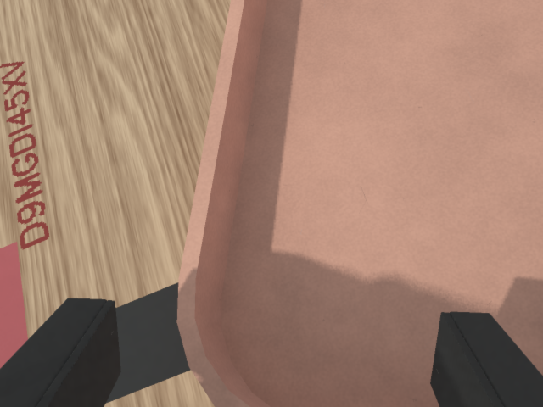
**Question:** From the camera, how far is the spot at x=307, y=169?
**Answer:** 14.8 centimeters

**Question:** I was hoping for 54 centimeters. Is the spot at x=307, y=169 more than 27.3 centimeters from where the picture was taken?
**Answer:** no

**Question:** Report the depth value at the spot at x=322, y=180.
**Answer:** 14.5 centimeters

